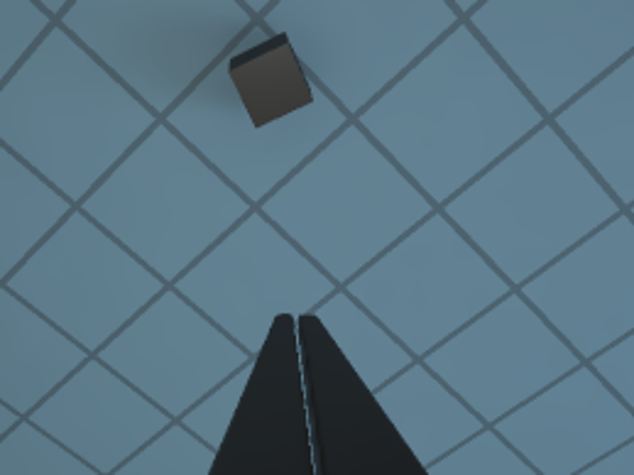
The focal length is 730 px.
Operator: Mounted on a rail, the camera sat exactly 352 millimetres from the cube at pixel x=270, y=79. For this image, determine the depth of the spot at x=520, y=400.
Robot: 484 millimetres
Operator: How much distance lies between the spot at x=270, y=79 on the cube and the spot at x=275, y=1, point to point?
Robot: 44 millimetres
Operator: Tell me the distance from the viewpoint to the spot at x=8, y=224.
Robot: 405 millimetres
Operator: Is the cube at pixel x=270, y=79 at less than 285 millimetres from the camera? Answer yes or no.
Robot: no
